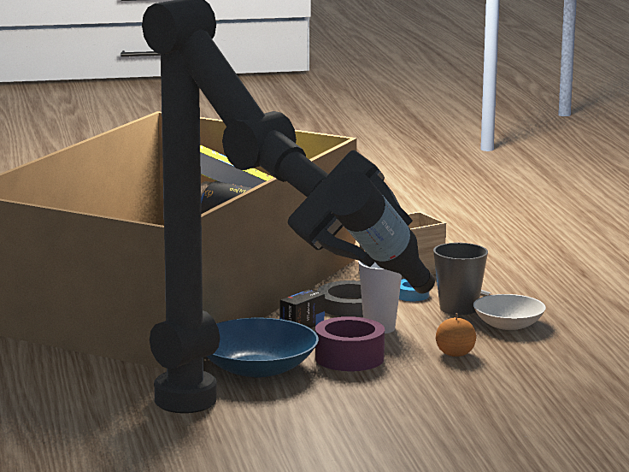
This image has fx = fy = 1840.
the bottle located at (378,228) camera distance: 2.2 m.
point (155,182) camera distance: 3.34 m.
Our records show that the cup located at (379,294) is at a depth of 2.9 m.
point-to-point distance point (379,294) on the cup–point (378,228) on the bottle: 0.66 m.
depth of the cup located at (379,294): 2.9 m.
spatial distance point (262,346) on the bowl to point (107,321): 0.24 m.
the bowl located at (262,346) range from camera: 2.84 m.
